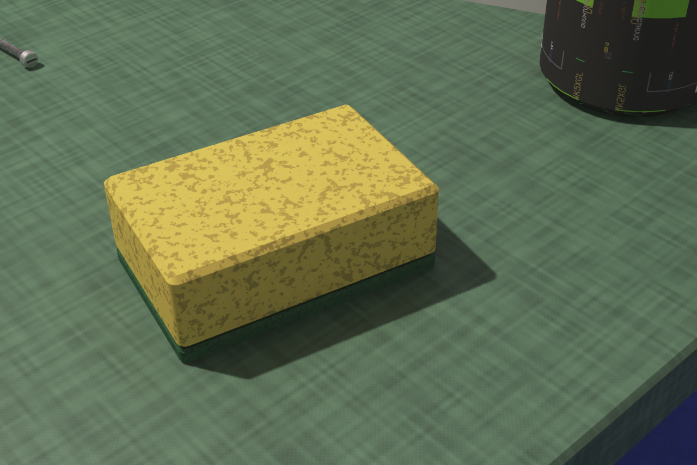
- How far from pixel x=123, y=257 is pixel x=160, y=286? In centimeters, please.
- 4.8 cm
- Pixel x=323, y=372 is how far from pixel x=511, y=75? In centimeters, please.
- 19.8 cm
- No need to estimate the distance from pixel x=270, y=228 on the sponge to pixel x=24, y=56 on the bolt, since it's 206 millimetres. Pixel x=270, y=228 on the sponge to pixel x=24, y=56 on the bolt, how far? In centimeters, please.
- 20.6 cm
